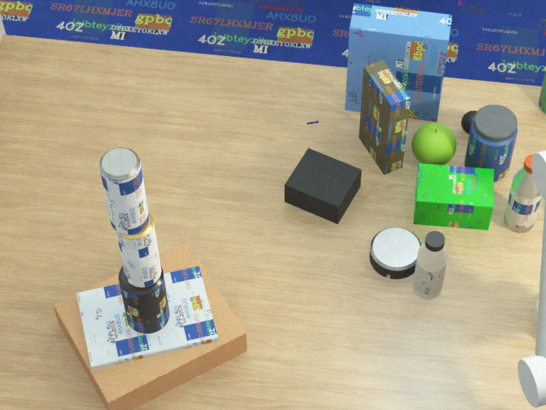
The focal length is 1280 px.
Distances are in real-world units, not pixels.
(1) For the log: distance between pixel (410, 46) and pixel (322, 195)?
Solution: Approx. 0.29 metres
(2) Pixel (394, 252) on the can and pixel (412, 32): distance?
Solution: Approx. 0.37 metres
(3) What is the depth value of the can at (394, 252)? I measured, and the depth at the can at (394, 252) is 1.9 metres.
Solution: 1.9 metres
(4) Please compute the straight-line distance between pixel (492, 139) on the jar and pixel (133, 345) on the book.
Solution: Approx. 0.62 metres
